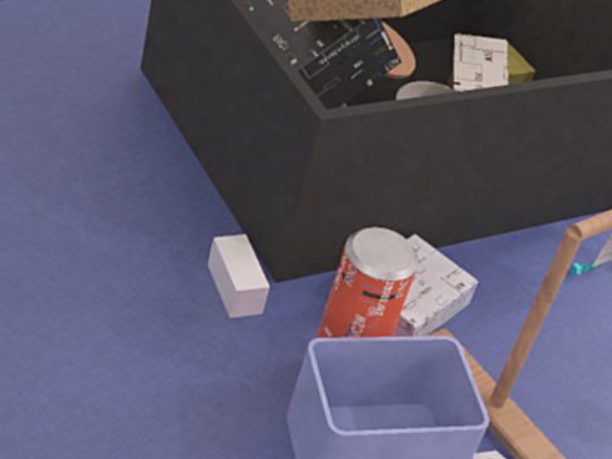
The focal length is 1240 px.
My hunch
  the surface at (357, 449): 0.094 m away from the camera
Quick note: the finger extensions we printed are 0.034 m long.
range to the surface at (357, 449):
0.832 m.
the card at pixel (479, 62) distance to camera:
1.233 m.
